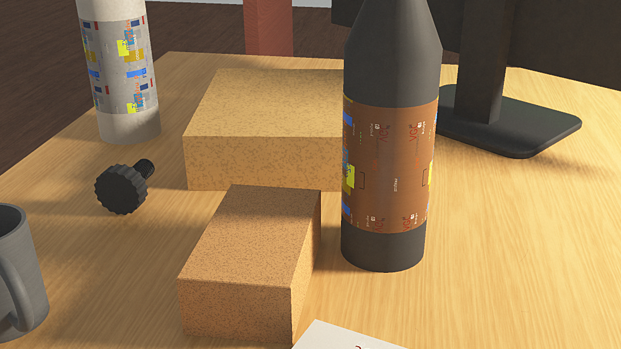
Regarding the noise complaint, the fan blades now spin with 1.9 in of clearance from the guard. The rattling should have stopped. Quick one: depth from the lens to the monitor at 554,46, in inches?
Close to 29.6 in.
